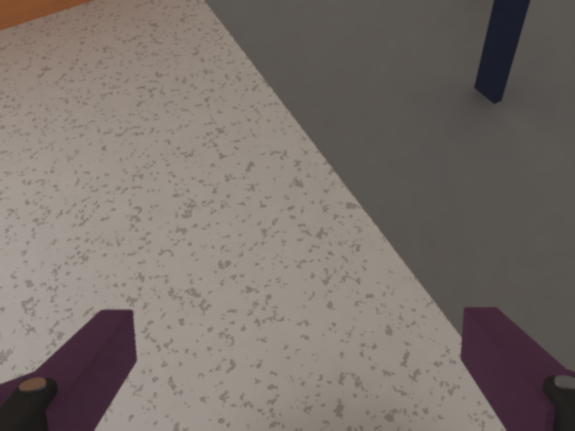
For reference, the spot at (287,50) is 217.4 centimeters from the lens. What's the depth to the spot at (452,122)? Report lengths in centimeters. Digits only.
180.5
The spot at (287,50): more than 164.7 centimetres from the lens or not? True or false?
True
